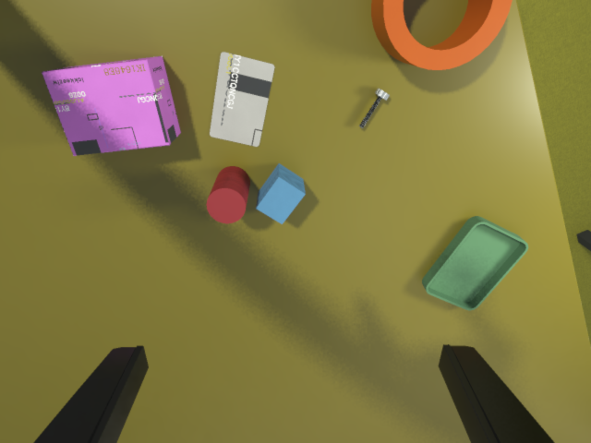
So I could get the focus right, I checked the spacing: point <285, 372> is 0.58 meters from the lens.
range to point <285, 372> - 0.58 meters
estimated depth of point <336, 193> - 0.45 meters
